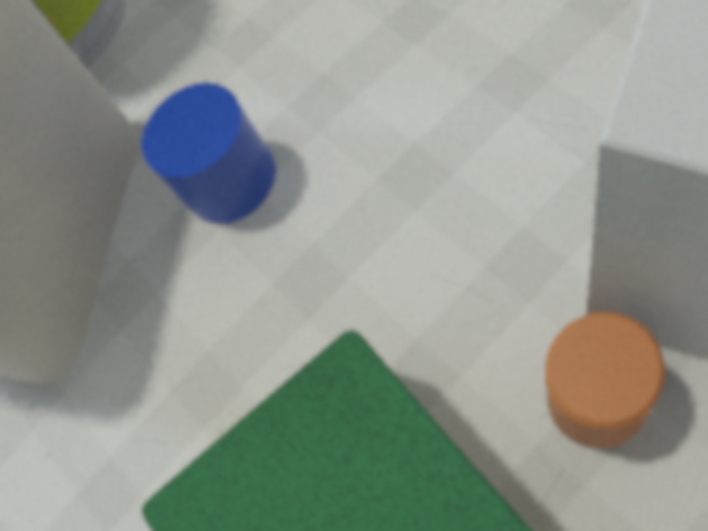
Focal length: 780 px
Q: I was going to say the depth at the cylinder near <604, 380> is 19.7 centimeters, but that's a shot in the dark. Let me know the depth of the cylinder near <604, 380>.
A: ~15.4 centimeters.
